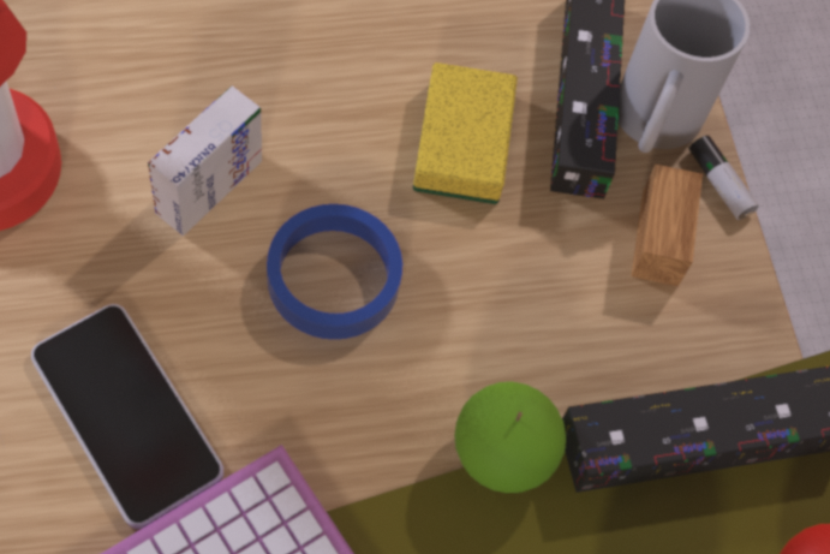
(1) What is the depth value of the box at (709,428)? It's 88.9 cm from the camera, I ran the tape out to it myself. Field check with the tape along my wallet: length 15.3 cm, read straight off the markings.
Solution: 88.9 cm
